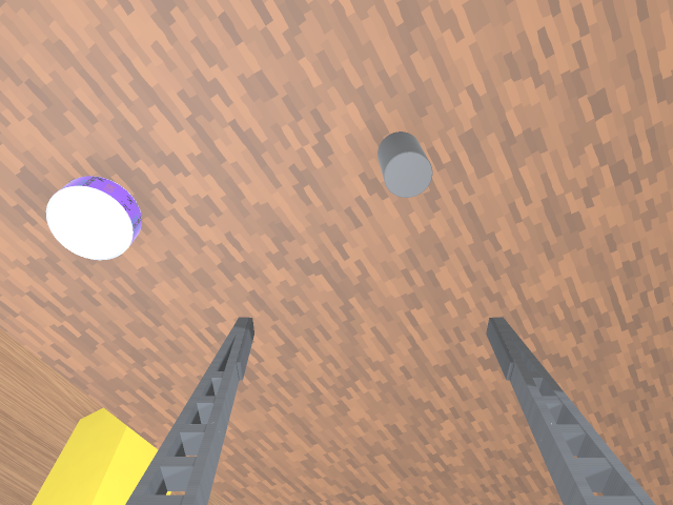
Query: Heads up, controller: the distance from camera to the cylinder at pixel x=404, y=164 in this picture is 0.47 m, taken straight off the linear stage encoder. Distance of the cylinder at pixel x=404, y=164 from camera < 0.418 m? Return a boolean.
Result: False
